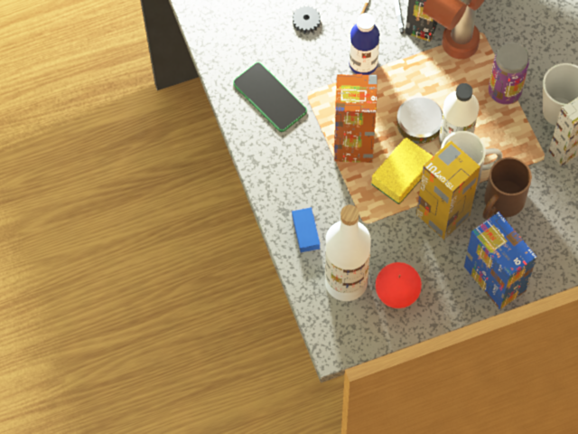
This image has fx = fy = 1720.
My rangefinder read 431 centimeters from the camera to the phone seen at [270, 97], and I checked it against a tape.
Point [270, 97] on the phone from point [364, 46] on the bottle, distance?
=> roughly 28 centimeters
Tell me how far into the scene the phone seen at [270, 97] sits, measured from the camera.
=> 431 centimeters
